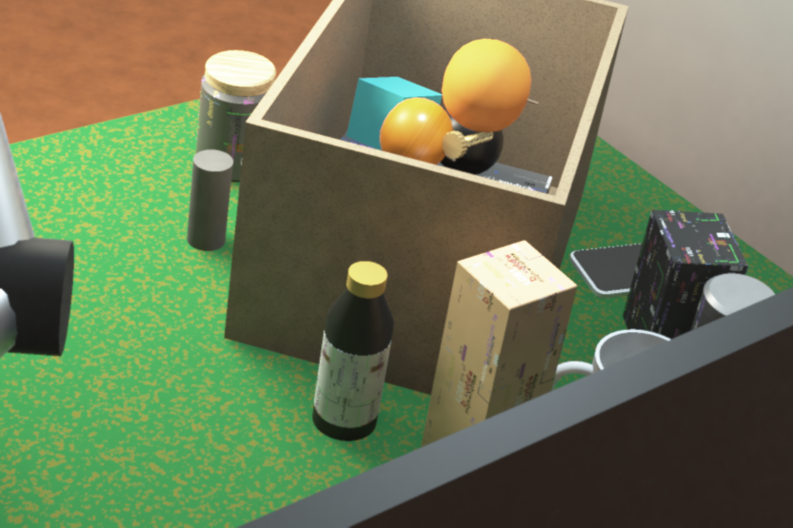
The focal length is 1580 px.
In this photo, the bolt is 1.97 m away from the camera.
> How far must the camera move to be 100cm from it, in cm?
97cm
